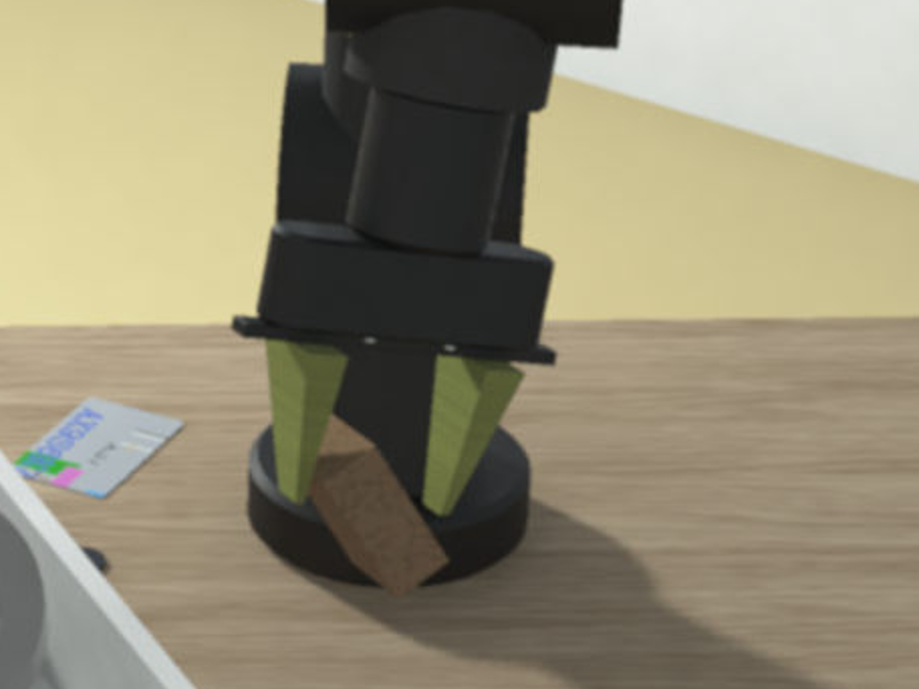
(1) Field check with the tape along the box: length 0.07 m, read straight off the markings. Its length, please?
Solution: 0.07 m.
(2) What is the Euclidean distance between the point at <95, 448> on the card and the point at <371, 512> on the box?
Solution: 0.48 m.
